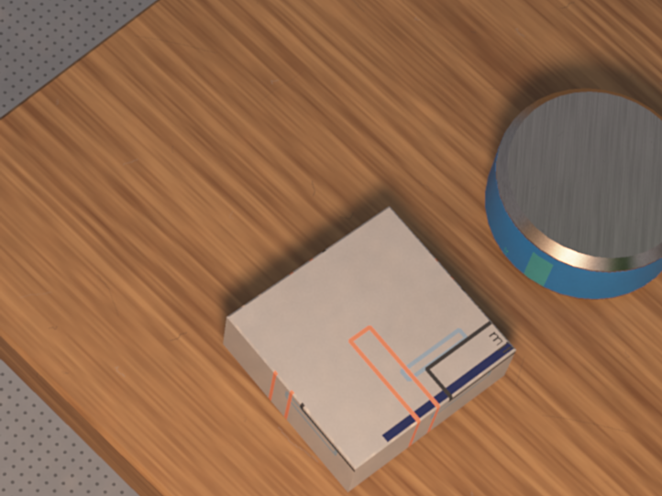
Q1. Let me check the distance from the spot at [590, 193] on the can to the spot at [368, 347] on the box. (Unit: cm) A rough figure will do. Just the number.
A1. 11

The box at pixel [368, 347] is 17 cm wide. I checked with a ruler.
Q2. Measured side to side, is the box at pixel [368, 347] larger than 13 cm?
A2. Yes.

